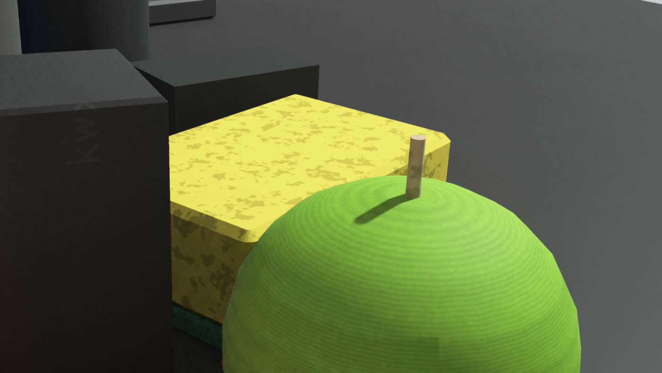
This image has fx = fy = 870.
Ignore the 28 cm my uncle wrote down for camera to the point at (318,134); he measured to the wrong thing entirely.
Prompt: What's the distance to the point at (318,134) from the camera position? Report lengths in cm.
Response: 24.6 cm

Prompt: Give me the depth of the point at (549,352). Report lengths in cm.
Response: 13.3 cm

